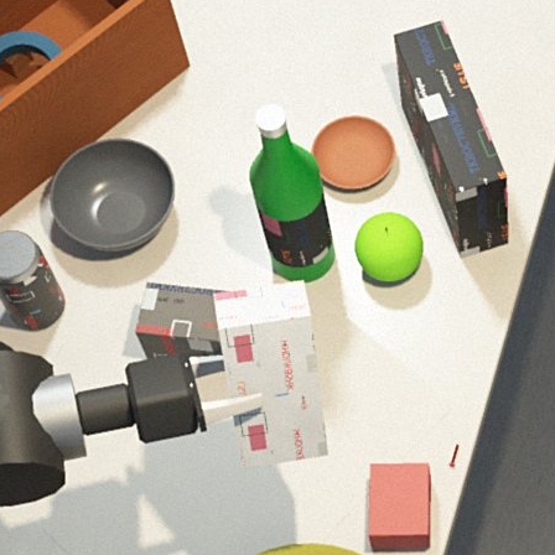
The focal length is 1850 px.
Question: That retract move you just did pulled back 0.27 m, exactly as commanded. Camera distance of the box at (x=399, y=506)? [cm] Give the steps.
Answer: Actual size ≈ 6.5 cm
Edges: (369, 506), (430, 506)
Size in the image = 430 − 369 = 61 px
Depth = focal length × actual size / size in the image = 1850 × 6.5 / 61 = 197.1 cm
